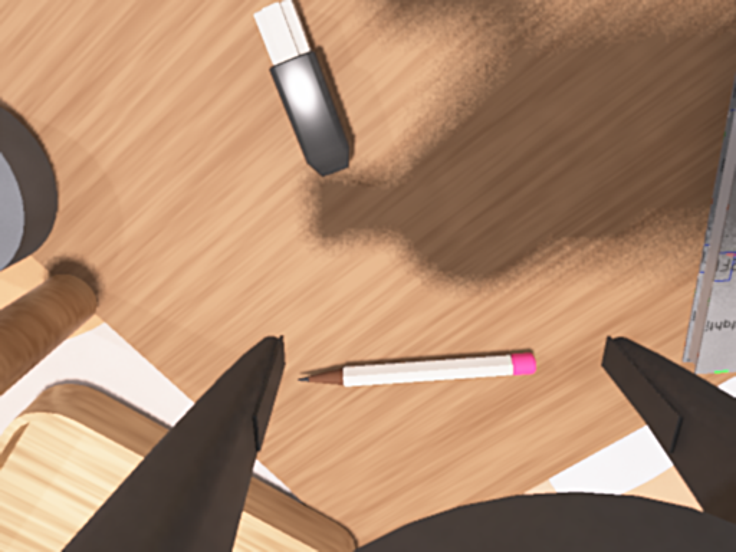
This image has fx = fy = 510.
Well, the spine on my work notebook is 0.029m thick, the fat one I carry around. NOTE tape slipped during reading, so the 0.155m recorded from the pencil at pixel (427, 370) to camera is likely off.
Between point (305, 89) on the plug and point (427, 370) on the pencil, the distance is 0.111m.
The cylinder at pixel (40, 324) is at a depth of 0.165m.
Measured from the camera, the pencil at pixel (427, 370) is 0.197m away.
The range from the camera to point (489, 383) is 0.207m.
